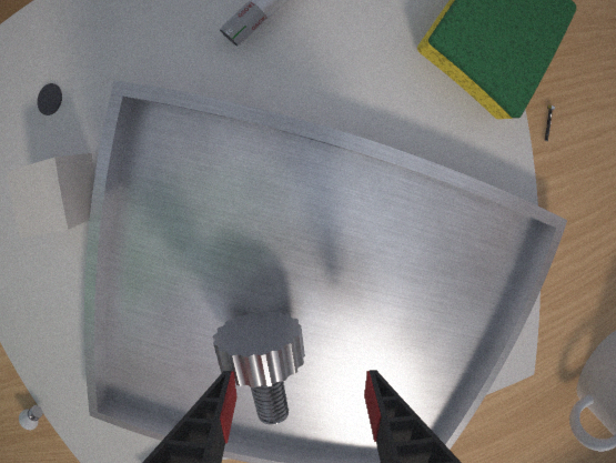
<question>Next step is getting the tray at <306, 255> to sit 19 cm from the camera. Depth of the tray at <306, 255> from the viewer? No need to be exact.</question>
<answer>20 cm.</answer>
